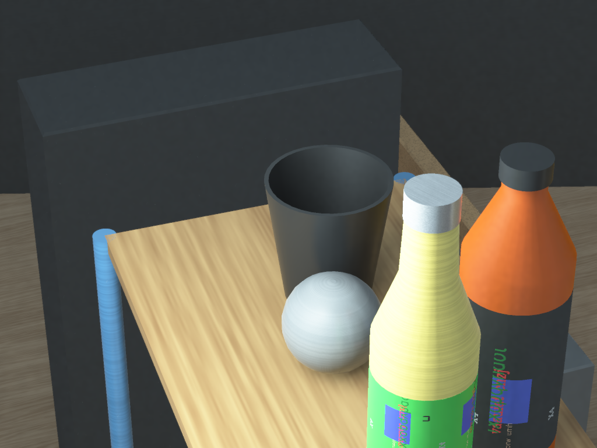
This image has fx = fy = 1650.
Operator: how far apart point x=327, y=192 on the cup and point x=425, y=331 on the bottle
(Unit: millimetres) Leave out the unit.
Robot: 298
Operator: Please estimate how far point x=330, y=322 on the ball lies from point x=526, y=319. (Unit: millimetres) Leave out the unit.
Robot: 154
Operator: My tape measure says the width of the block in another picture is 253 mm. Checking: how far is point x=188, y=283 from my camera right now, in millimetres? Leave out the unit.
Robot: 1160
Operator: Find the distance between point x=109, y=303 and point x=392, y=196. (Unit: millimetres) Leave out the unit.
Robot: 227
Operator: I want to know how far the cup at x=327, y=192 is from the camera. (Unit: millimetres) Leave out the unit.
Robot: 1148
